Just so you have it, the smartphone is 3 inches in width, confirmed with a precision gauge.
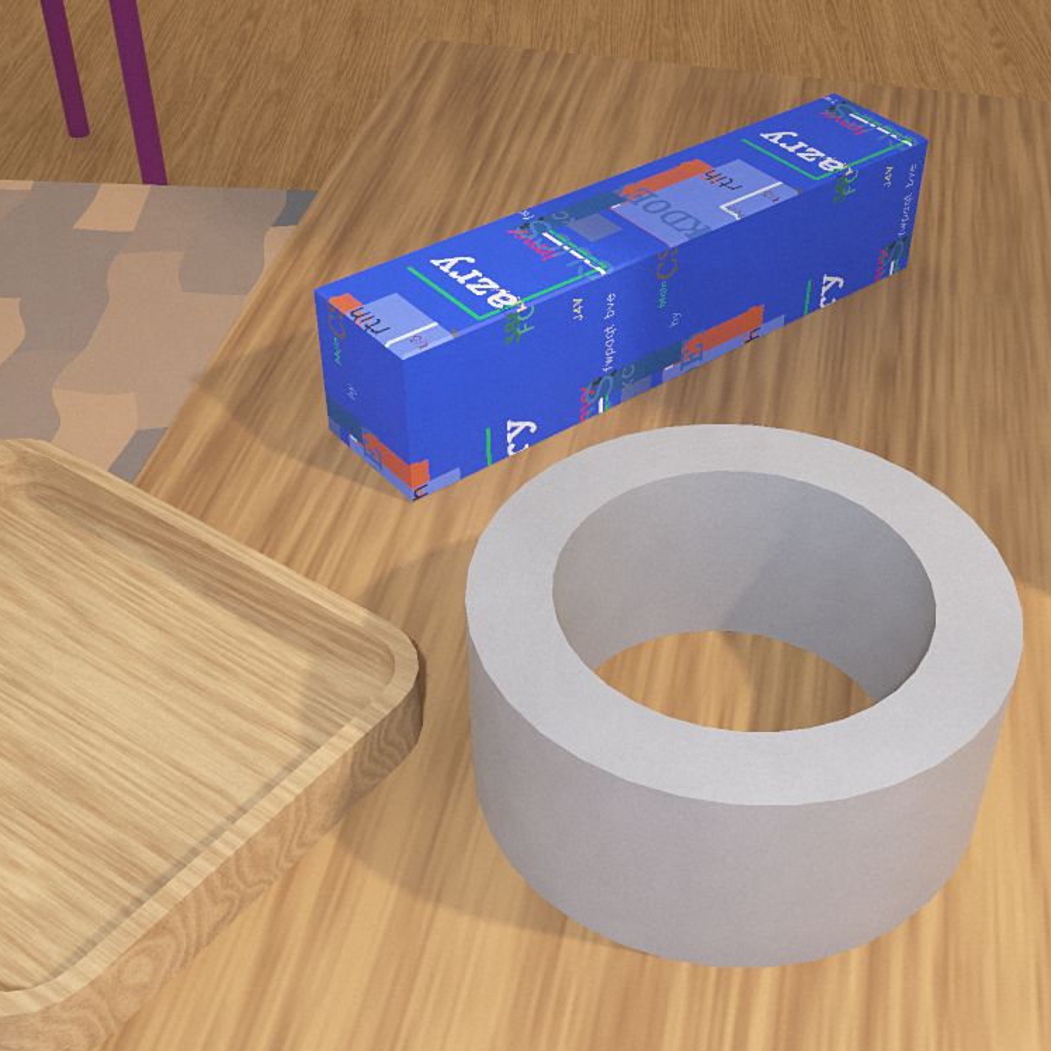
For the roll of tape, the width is 4 inches.
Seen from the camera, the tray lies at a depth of 13 inches.
